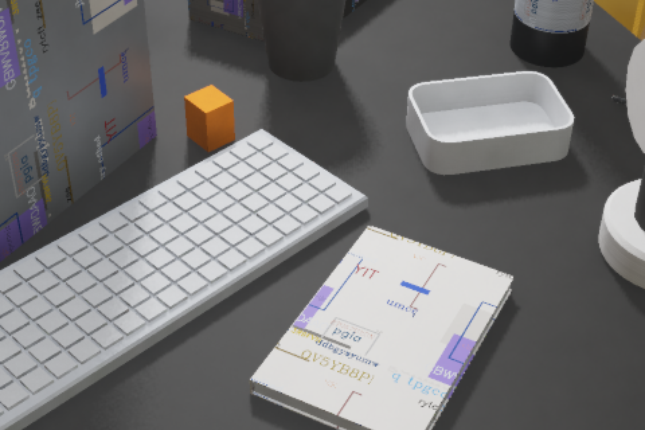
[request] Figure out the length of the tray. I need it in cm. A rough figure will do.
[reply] ~15cm.
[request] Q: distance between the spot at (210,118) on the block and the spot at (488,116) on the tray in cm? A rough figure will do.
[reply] ~26cm.
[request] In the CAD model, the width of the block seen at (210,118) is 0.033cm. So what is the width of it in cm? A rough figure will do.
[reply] Roughly 4cm. The 0.033cm figure must have the wrong number or unit.
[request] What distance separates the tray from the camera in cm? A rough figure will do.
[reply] ~108cm.
